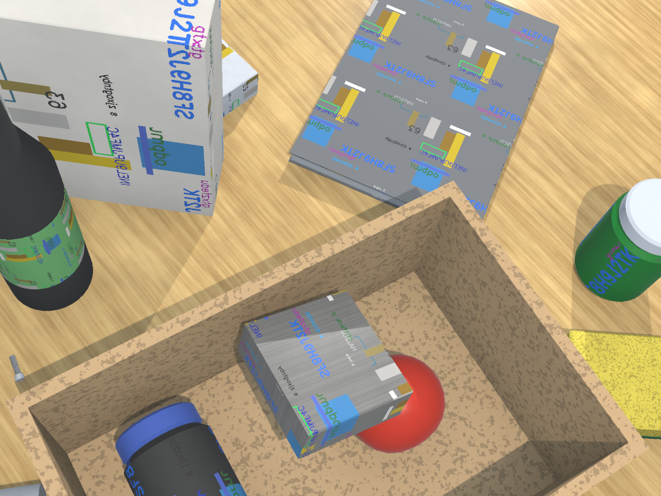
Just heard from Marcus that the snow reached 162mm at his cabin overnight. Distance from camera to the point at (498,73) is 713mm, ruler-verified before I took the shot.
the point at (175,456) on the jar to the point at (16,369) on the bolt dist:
148mm
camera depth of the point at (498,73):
713mm
